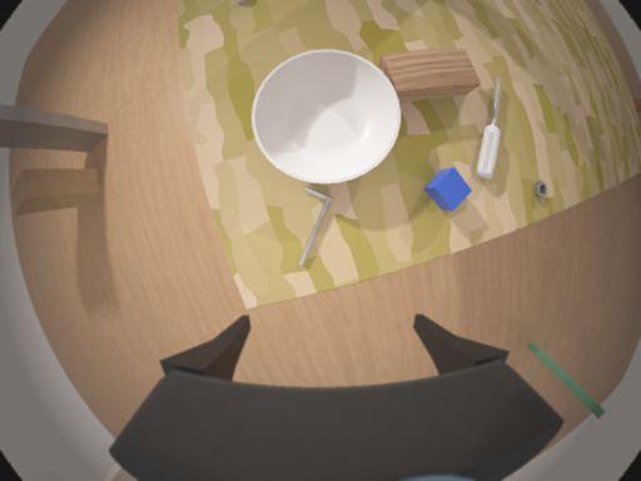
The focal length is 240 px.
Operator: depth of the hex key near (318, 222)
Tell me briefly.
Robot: Estimated at 22.9 cm.
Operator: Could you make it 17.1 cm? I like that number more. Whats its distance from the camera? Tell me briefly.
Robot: Roughly 22.9 cm from the viewpoint.
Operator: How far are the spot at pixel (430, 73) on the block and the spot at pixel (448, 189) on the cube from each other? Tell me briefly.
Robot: Straight line: 11.4 cm.
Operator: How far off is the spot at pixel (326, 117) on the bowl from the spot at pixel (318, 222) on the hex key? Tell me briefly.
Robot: Estimated: 10.5 cm.
